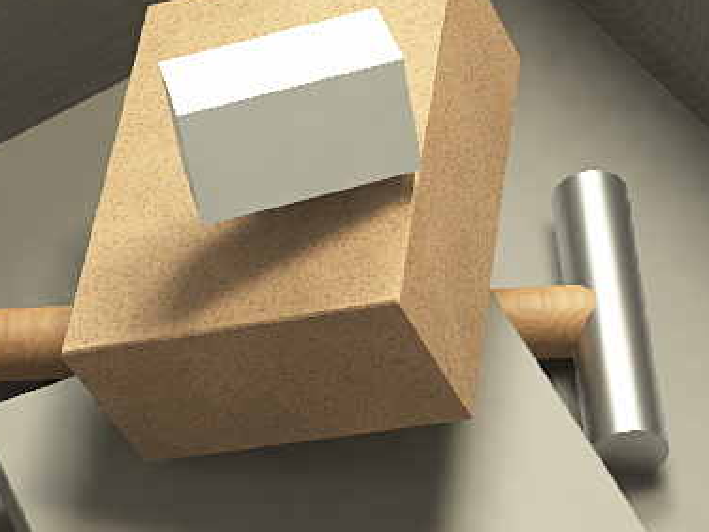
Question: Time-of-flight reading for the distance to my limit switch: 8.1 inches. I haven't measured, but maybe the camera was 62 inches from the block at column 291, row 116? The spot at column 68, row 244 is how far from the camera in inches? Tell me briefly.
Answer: I'd estimate 36.4 inches.

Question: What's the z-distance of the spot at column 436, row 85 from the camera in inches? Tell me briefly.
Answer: Around 30.8 inches.

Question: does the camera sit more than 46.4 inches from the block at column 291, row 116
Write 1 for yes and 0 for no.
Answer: 0

